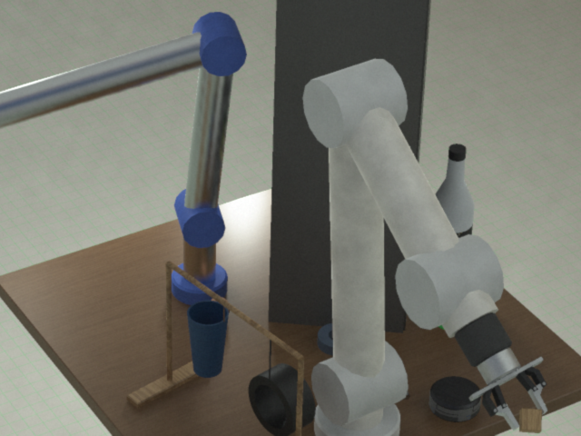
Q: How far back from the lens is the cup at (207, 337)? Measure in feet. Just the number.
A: 10.8
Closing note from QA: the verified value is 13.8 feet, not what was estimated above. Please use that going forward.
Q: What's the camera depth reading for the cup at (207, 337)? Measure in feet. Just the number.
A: 13.8
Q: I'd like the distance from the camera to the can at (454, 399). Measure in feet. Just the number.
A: 14.4
